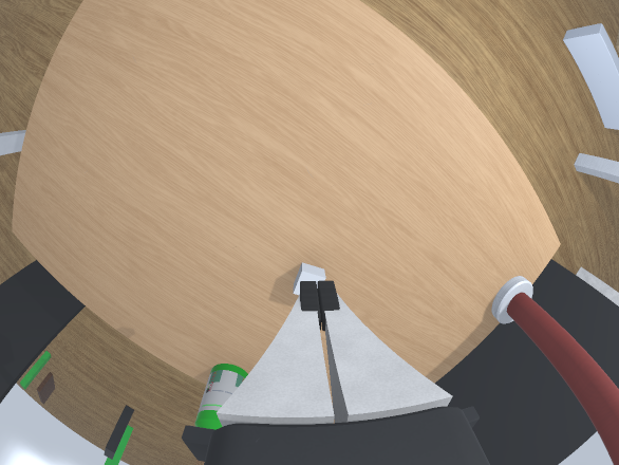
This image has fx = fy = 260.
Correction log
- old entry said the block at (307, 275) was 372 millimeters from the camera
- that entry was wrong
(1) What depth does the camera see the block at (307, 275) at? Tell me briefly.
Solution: The scene depth at the block at (307, 275) is 303 millimeters.
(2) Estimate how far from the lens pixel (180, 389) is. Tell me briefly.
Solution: Along the camera's viewing axis, pixel (180, 389) is 1267 millimeters out.
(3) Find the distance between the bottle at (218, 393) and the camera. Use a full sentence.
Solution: The range from the camera to the bottle at (218, 393) is 321 millimeters.
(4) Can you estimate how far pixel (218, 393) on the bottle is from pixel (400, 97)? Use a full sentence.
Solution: The straight-line distance between pixel (218, 393) on the bottle and pixel (400, 97) is 461 millimeters.
